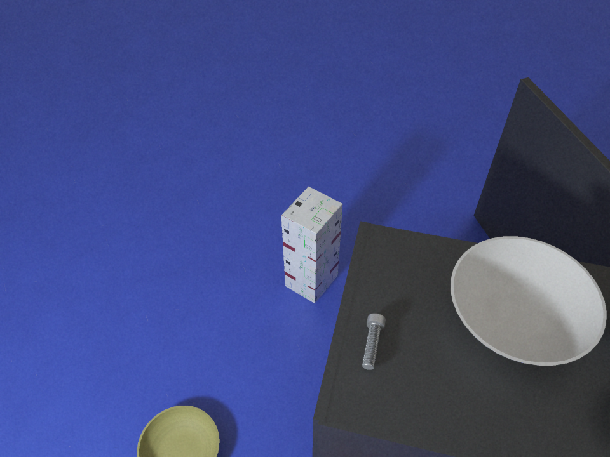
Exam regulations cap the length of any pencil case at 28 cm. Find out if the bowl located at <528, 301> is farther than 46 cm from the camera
Yes
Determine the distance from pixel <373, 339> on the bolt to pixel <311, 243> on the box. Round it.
Roughly 31 cm in a straight line.
